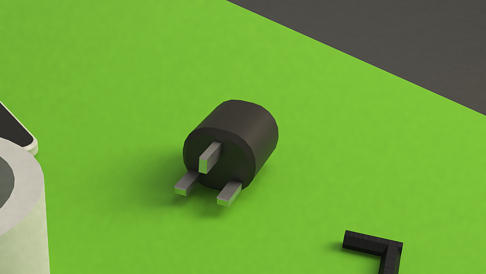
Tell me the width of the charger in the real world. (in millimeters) 38 millimetres
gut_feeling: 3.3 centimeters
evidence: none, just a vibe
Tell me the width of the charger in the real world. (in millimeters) 38 millimetres
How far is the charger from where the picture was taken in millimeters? 339 millimetres
